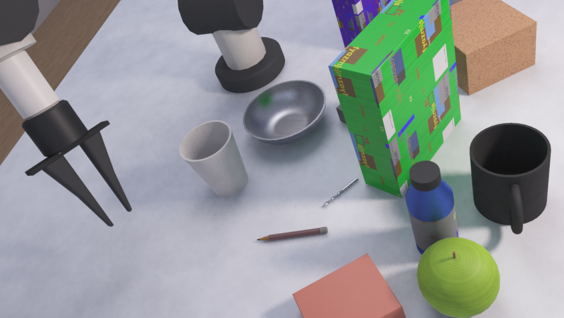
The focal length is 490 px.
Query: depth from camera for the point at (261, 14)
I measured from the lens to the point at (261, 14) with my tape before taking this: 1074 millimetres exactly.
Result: 1074 millimetres
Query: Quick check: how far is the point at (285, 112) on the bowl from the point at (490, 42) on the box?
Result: about 412 millimetres
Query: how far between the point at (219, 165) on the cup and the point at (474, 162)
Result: about 413 millimetres
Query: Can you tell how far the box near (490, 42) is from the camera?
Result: about 832 millimetres
